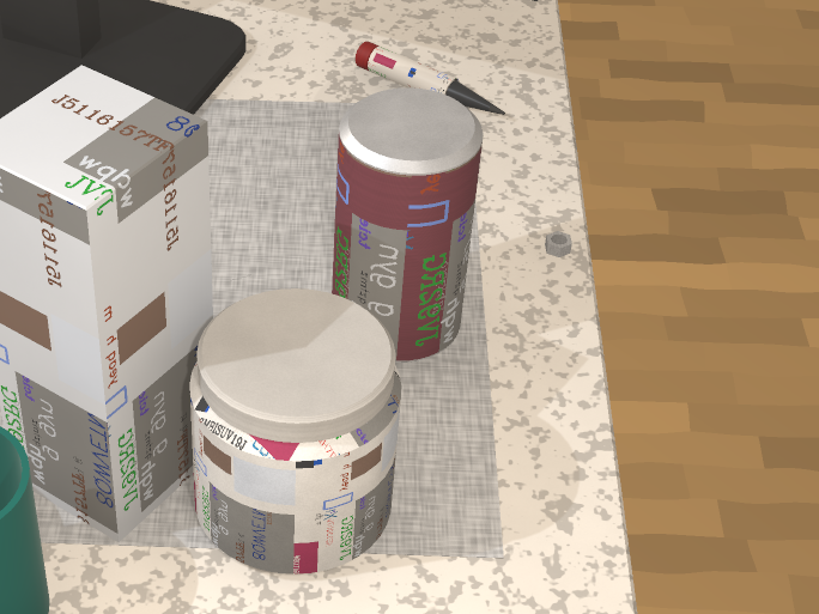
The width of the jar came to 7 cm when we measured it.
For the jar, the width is 7 cm.
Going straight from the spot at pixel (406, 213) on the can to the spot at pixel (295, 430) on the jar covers 12 cm.
